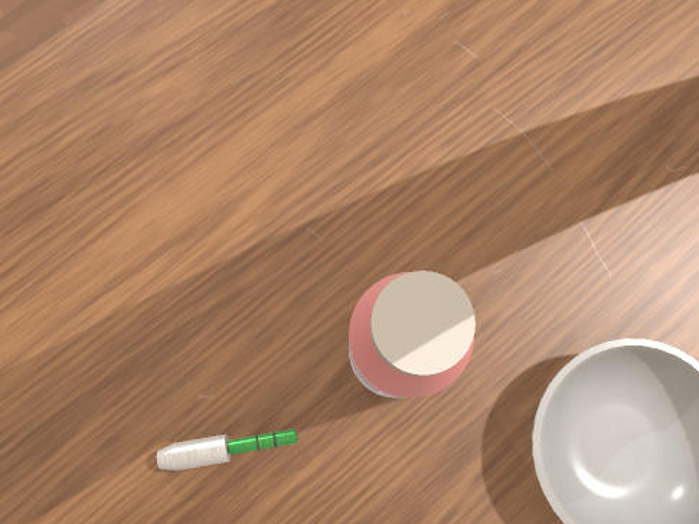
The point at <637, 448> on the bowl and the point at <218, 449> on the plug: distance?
around 18.6 centimetres

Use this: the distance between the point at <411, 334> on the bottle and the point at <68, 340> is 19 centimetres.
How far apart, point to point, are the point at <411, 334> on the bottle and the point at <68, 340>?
19 centimetres

